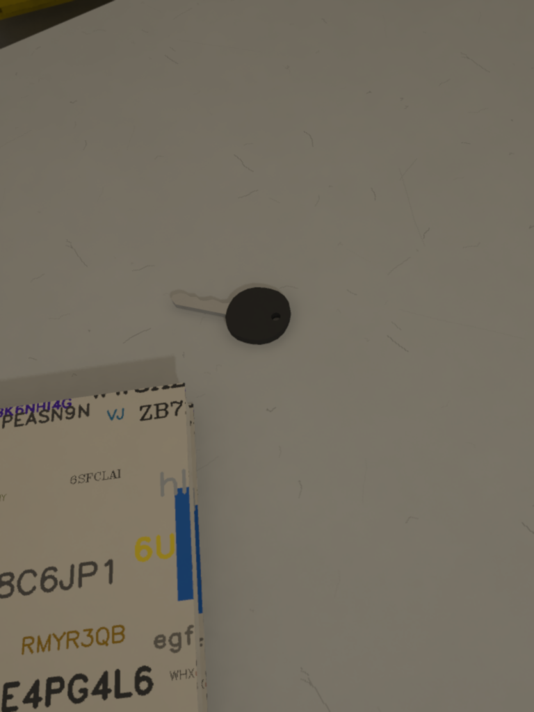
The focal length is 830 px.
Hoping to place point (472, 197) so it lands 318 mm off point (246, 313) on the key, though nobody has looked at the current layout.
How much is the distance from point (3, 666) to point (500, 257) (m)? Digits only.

0.248

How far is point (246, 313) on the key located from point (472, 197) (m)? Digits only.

0.117

